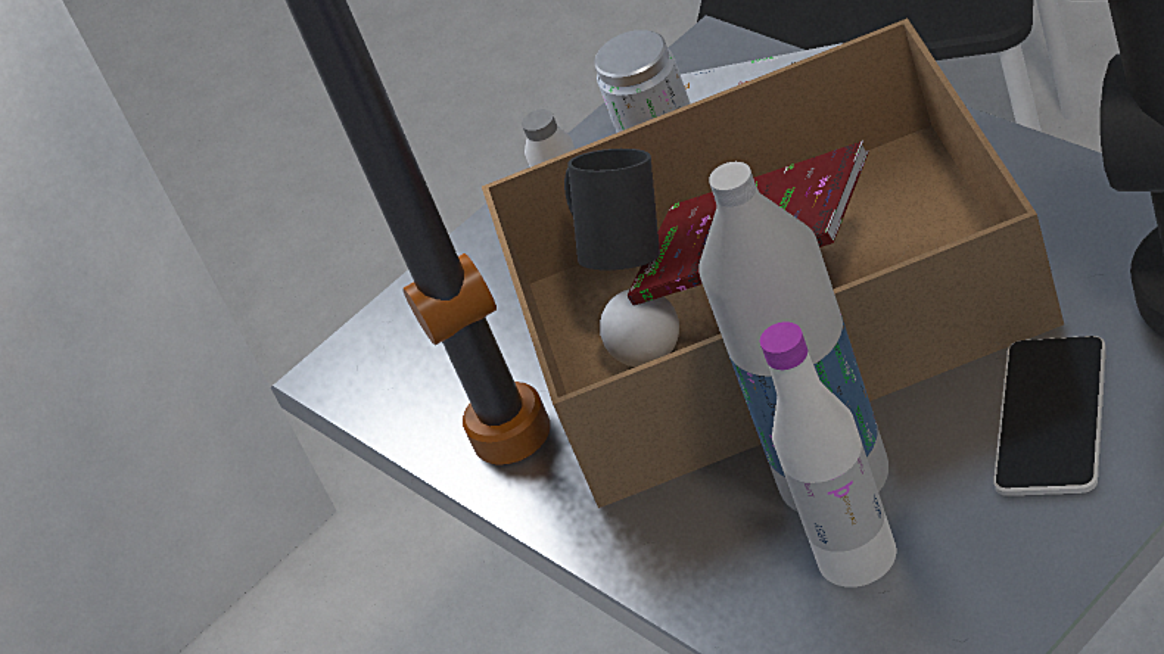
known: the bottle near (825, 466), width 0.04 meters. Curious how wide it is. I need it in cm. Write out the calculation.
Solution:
Actual span = 4.0 cm (as stated)
There's nothing to calculate: the width is 4.0 cm.
